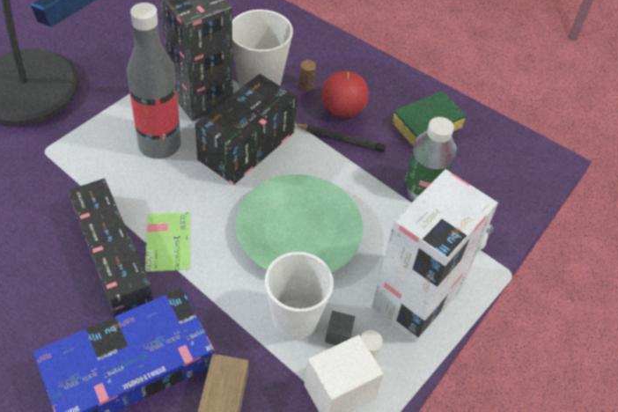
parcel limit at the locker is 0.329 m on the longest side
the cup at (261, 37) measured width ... 0.077 m
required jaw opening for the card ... 0.054 m
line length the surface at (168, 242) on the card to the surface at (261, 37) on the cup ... 0.349 m
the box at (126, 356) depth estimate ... 0.812 m
